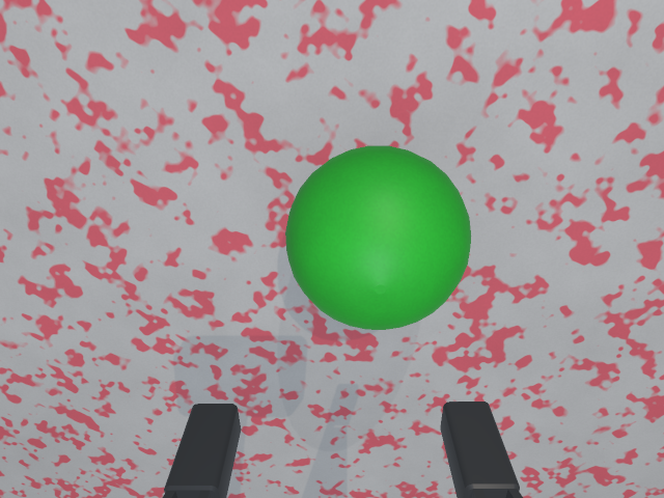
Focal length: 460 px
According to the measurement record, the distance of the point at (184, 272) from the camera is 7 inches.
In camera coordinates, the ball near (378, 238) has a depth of 4.3 inches.
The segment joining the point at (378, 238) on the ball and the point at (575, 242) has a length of 3.6 inches.
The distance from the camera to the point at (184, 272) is 7 inches.
